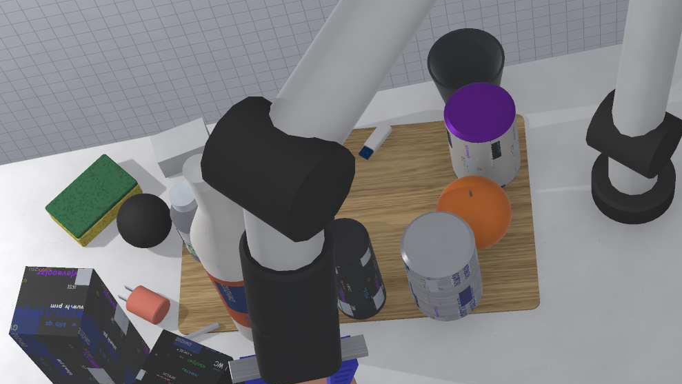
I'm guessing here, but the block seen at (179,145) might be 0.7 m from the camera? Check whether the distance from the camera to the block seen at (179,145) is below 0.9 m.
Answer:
No
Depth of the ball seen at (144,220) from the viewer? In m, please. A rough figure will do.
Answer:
1.5 m, roughly.
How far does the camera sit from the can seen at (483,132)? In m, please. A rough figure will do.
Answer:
It's about 1.4 m away.
